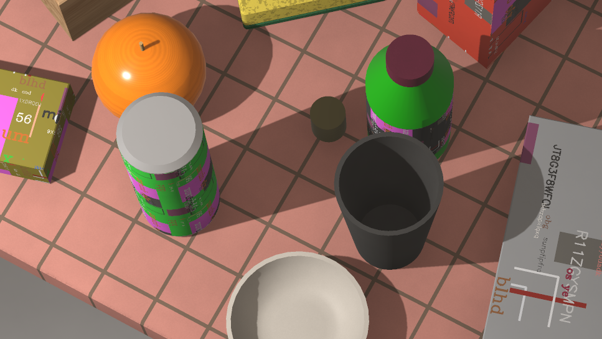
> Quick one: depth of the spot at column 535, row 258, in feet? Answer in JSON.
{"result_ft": 4.2}
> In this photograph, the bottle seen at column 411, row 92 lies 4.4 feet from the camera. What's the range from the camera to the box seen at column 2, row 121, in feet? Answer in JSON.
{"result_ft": 4.7}
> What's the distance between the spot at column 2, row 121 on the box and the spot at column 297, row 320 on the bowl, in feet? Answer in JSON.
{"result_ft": 0.8}
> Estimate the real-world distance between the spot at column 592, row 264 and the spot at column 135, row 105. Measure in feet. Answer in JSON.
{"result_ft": 1.1}
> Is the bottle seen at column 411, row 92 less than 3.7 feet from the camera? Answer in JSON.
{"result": false}
